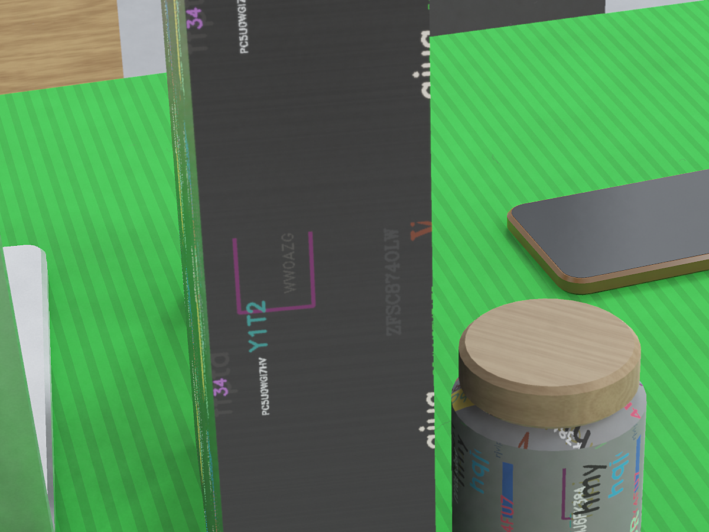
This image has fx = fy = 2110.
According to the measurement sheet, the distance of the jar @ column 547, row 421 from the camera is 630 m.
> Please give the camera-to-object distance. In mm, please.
630 m can't be right. It looks like about 626 millimetres.
